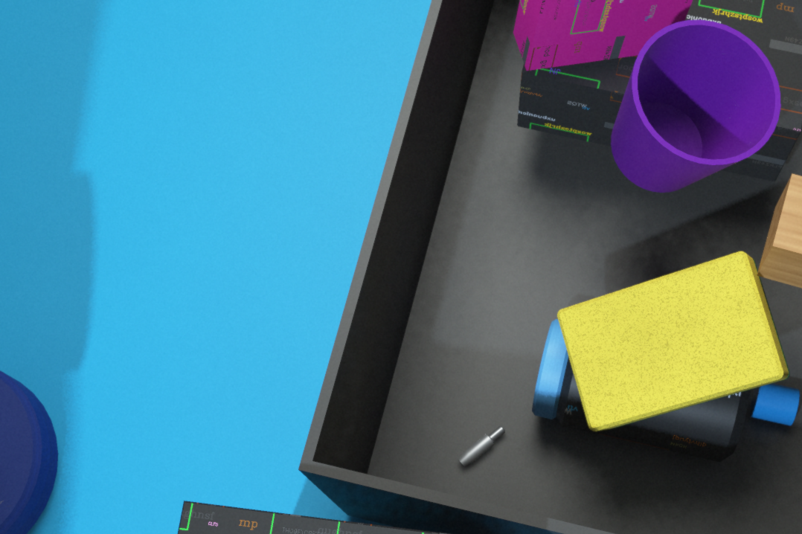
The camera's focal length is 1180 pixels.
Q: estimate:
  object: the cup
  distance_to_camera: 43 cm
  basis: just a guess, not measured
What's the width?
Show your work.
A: Depth ≈ 64.4 cm
Edges: (611, 137), (769, 62)
Apparent size = √((769 - 611)² + (137 - 62)²) = 175 px
Real size = depth · apparent size / focal length = 64.4 · 175 / 1180 = 9.6 cm
